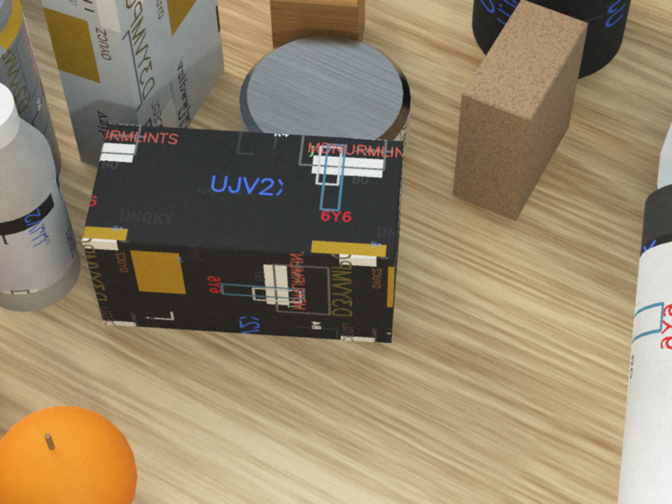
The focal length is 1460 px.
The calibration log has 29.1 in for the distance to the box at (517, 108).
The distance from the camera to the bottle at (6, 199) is 27.6 in.
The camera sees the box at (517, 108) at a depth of 29.1 in.
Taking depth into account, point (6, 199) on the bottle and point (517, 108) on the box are 10.1 in apart.
